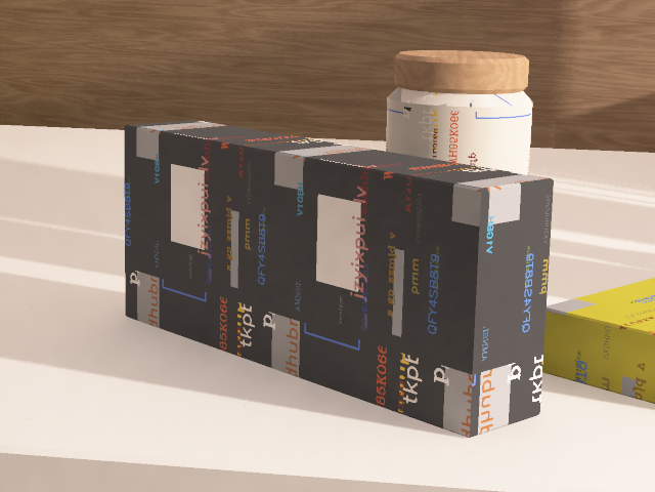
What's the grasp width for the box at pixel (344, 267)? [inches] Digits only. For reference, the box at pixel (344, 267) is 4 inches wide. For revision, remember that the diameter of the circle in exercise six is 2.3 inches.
4
